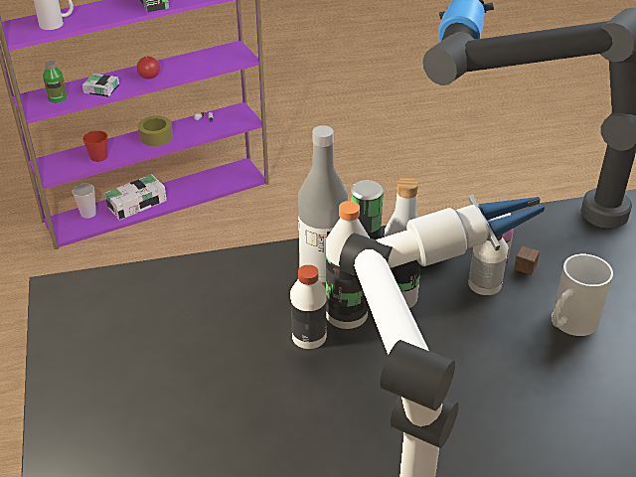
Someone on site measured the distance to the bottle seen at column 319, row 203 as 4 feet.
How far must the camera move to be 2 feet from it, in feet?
2 feet.
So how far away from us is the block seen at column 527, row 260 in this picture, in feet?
4.5 feet.
